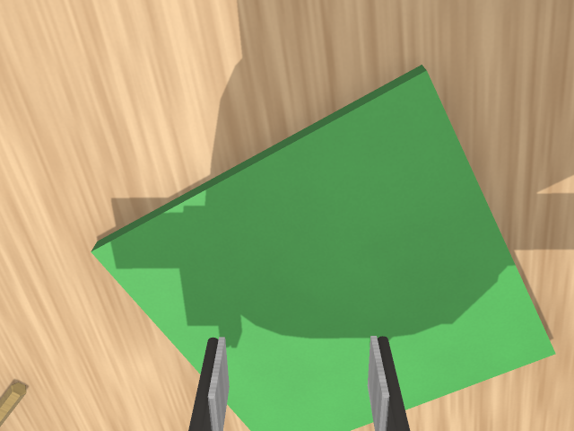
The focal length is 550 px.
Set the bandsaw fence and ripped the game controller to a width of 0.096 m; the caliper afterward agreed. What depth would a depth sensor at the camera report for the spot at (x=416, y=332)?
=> Approx. 0.158 m
